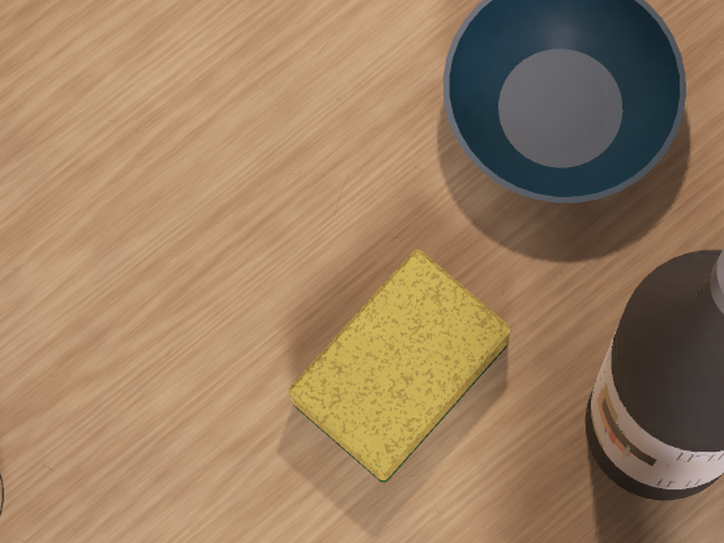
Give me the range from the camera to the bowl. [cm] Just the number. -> 98.9
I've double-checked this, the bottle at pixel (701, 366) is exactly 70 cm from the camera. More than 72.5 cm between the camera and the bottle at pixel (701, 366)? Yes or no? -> No.
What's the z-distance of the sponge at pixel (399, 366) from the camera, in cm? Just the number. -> 88.5
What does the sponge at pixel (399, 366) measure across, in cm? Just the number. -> 6
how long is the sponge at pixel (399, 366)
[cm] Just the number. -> 9
